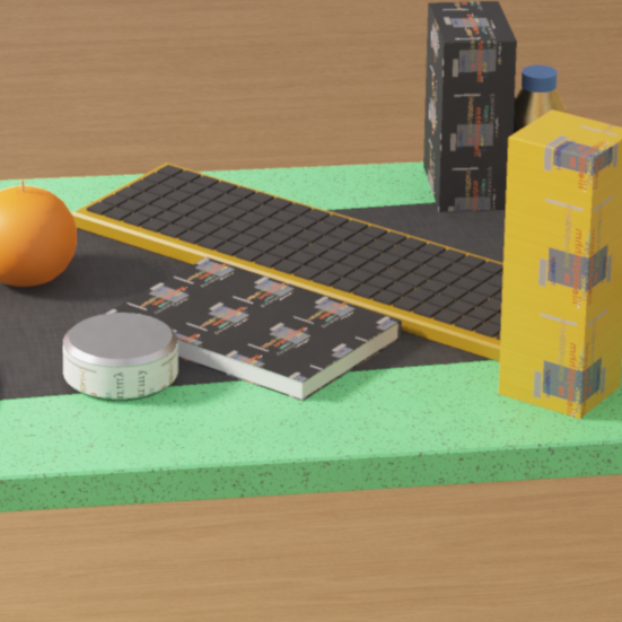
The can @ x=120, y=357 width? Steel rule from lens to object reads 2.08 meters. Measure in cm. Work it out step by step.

Depth = 208.0 cm (given)
Opposite edges: (63, 356), (176, 356)
Size in the image = 176 - 63 = 113 px
Focal length ≈ 3180 px
Physical size = depth · size in the image / focal length = 208.0 · 113 / 3180 = 7.4 cm
